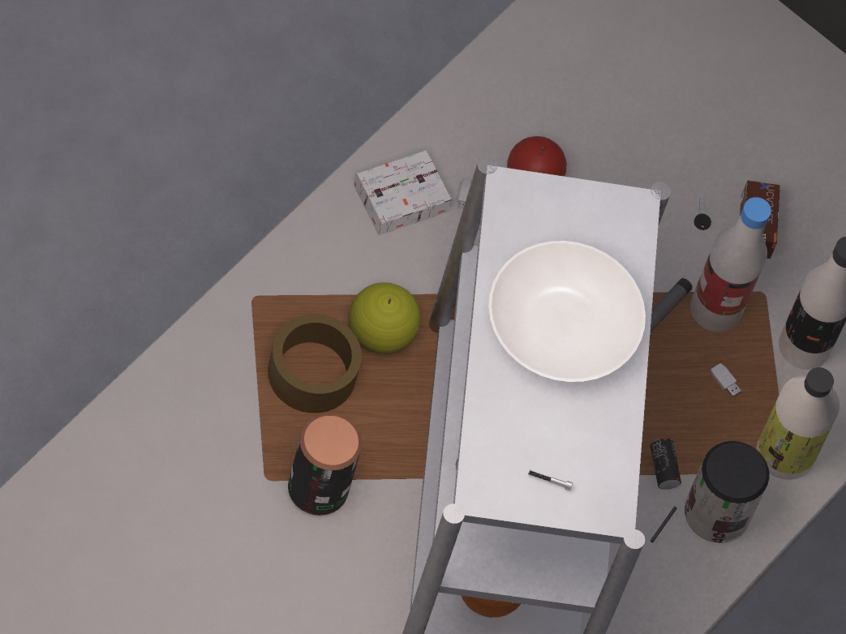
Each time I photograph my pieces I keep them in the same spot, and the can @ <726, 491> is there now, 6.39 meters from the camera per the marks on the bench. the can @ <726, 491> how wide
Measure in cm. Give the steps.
Distance = 639.0 cm (as stated)
Edges: (696, 477), (757, 506)
Size in the image = √((757 − 696)² + (506 − 477)²) = 68 px
Focal length ≈ 4690 px
Actual size = distance × size in the image / focal length = 639.0 × 68 / 4690 = 9.3 cm
